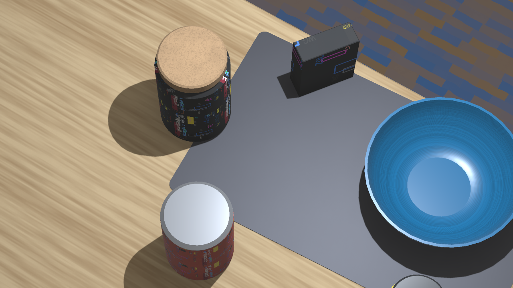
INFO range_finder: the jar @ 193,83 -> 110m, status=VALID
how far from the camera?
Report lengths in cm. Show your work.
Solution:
110m can't be right, so I'll go by the picture.
Actual size ~ 7.7 cm
Edges: (156, 85), (230, 82)
Apparent size = sqrt((230 - 156)**2 + (85 - 82)**2) = 74 px
Focal length ~ 1280 px
Distance from the camera = focal length * actual size / apparent size = 1280 * 7.7 / 74 = 133.2 cm
